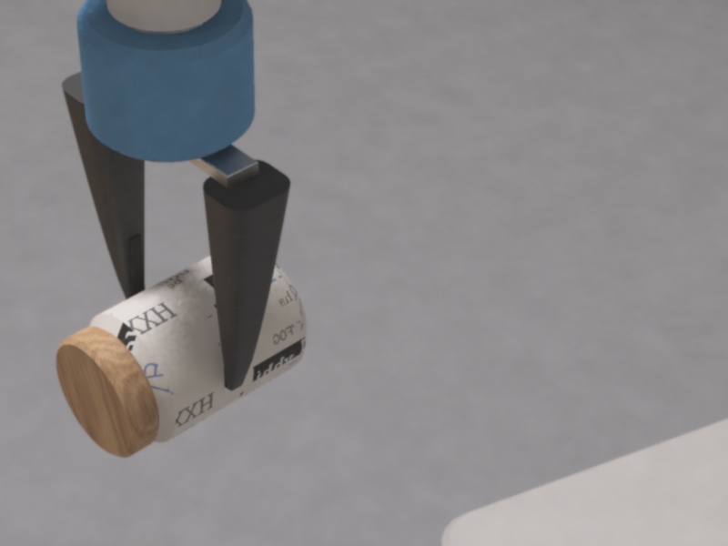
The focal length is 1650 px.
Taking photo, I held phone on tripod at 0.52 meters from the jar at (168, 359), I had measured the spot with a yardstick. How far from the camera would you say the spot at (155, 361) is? 0.518 meters.
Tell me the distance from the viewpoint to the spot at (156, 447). 1.614 meters.
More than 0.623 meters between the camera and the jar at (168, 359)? Nope.
